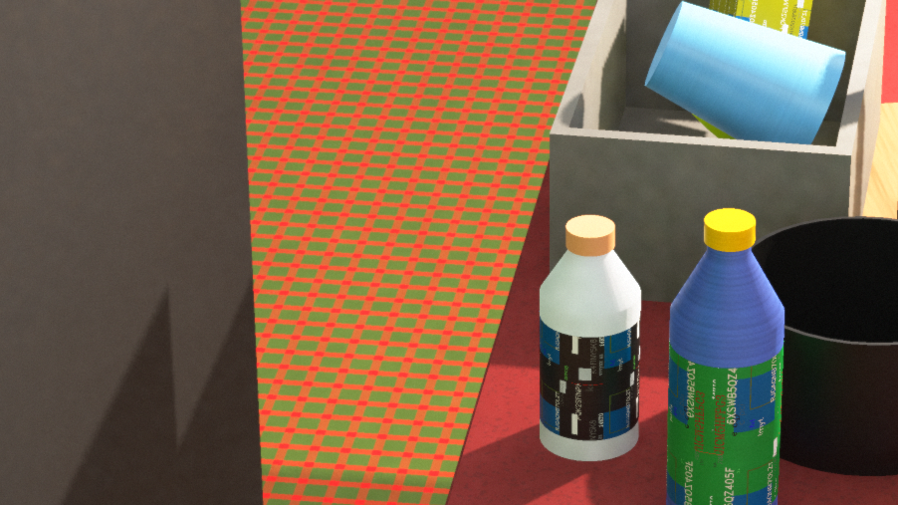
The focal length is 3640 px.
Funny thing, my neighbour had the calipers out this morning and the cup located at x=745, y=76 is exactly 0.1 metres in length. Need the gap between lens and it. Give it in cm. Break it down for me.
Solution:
Actual span ~ 10.0 cm (from the question)
Opposite edges: (656, 53), (827, 106)
Apparent span = sqrt((827 - 656)**2 + (106 - 53)**2) = 179 px
Depth = focal length * actual span / apparent span = 3640 * 10.0 / 179 = 203.4 cm
